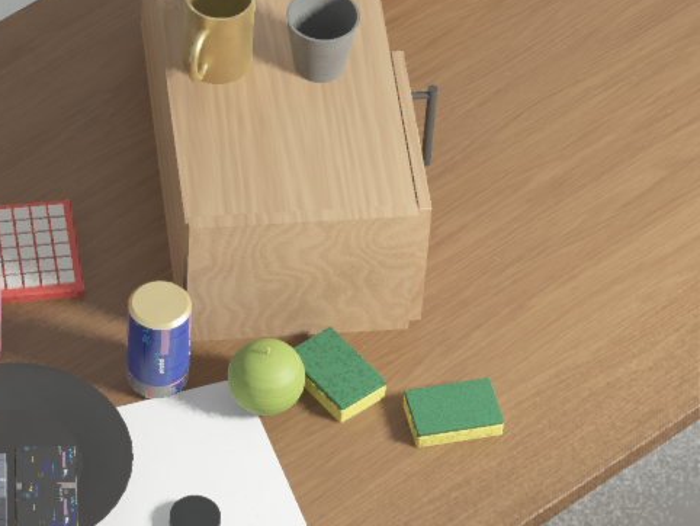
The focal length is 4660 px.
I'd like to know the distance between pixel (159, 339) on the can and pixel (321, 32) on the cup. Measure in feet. 1.3 feet
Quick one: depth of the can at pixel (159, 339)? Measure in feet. 15.8 feet
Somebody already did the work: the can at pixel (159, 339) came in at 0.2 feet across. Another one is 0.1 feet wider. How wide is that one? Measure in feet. 0.3 feet
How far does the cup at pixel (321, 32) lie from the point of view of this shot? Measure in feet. 15.7 feet
